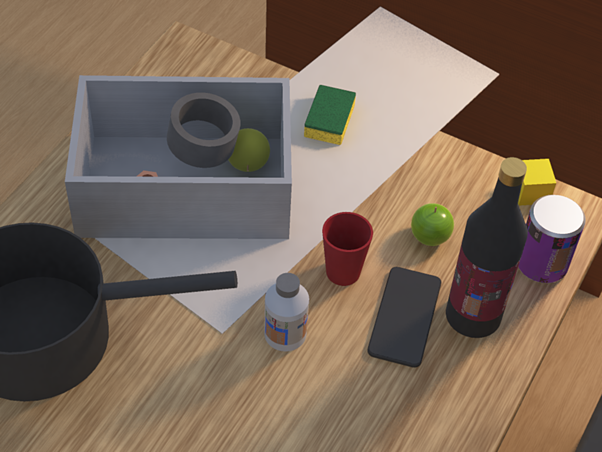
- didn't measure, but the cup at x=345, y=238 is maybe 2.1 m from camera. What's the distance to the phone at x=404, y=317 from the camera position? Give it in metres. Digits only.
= 1.55
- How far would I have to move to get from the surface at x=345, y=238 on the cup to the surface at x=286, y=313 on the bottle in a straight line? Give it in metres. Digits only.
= 0.18
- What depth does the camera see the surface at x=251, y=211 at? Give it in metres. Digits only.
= 1.59
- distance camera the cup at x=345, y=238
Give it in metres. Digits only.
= 1.59
